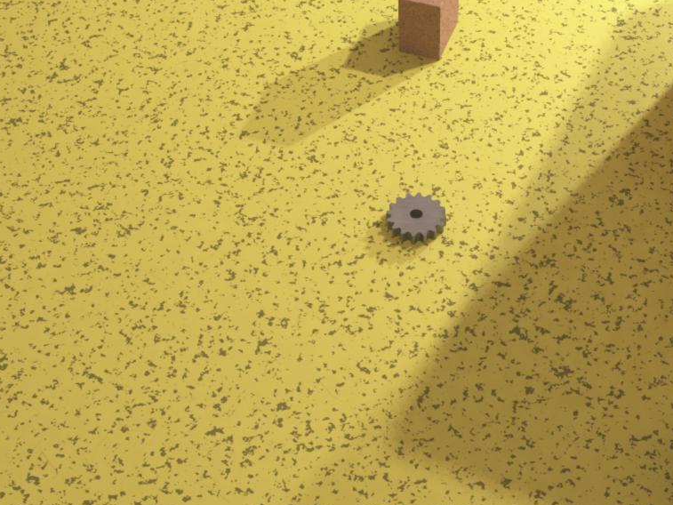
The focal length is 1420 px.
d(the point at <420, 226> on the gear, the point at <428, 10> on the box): 23 centimeters
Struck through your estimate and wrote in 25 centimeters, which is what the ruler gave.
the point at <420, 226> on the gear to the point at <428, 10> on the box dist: 25 centimeters
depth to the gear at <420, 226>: 128 centimeters
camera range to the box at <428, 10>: 141 centimeters
